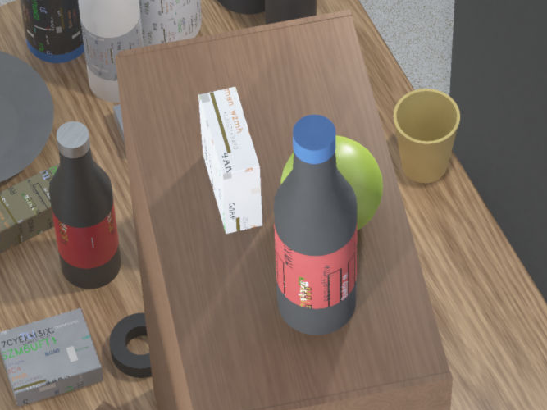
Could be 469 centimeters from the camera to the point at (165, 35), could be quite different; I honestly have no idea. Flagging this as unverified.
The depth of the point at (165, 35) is 297 centimeters.
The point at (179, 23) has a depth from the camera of 296 centimeters.
